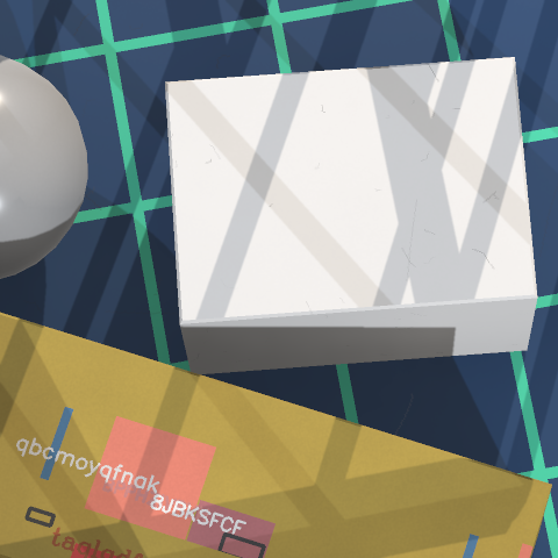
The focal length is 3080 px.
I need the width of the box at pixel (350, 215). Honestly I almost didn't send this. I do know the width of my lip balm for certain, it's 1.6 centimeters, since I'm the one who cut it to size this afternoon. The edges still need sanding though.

9.9 centimeters.

